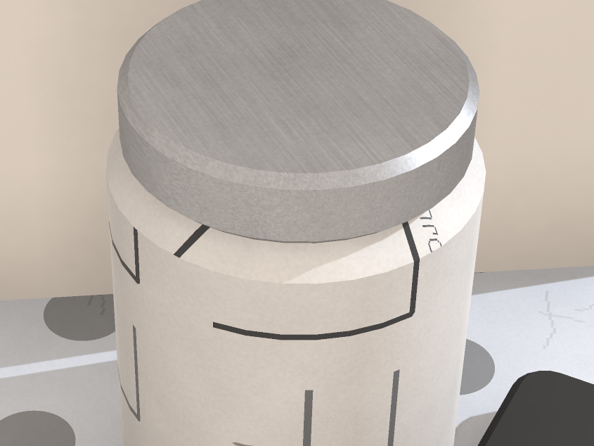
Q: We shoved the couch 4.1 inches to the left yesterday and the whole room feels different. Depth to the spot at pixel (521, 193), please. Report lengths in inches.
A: about 15.5 inches
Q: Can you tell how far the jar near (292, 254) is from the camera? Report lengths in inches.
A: about 11.2 inches
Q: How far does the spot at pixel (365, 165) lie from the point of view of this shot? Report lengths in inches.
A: about 10.9 inches
